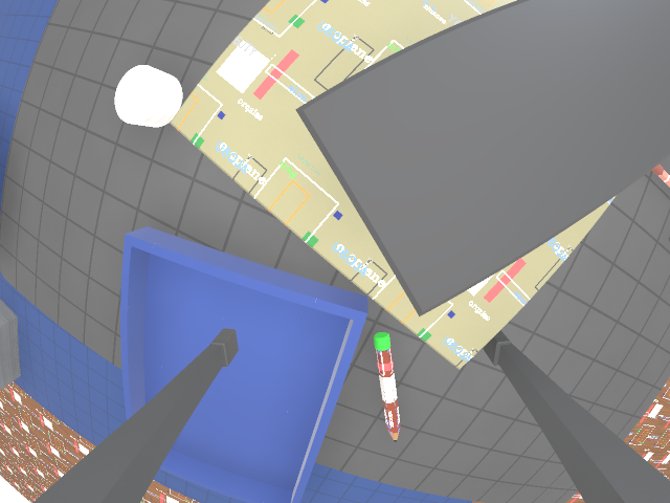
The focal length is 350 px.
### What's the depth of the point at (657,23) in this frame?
29mm

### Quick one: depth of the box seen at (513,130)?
37mm

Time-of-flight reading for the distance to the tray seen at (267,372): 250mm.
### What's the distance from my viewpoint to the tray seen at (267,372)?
250mm

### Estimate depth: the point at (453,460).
263mm

